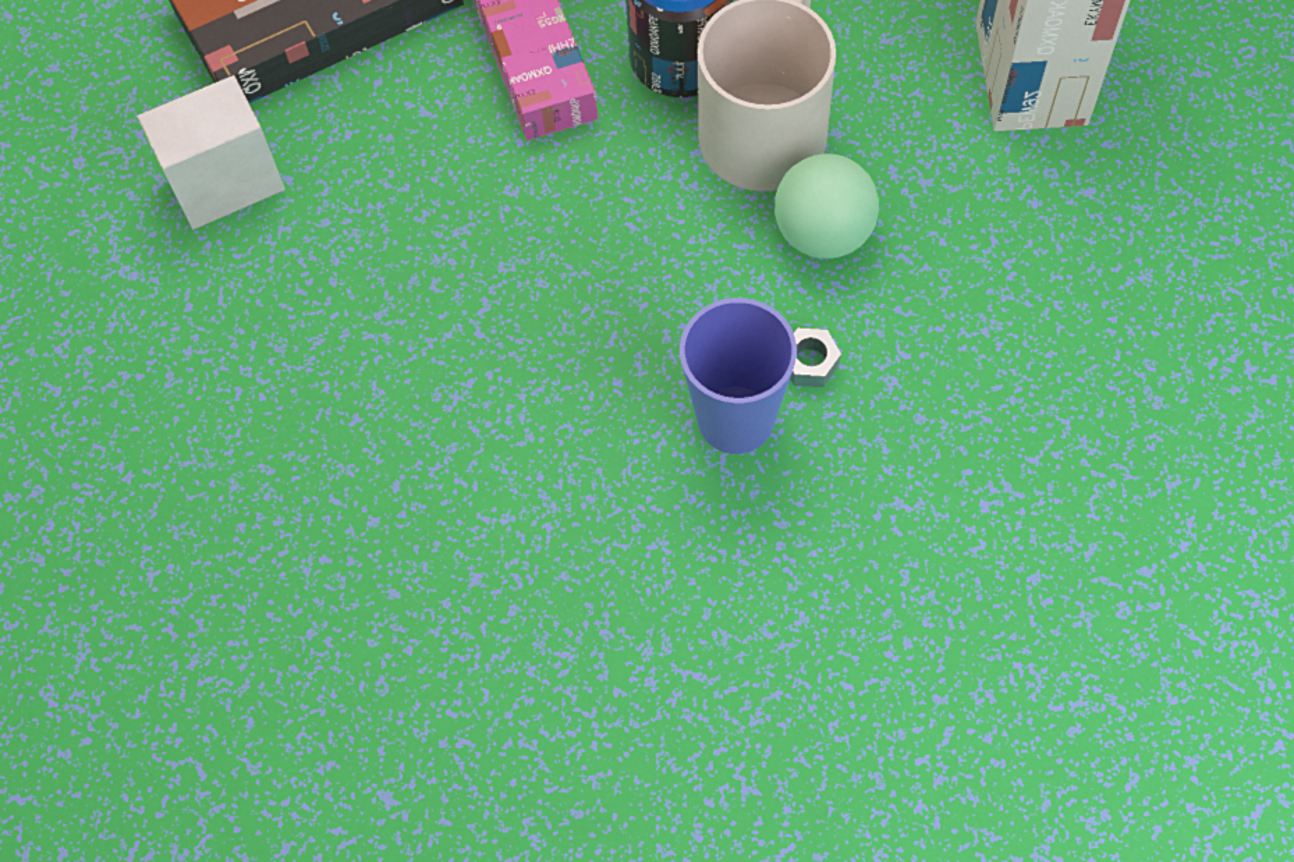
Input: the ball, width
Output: 0.065 m.
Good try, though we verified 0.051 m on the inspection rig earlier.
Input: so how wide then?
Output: 0.051 m.
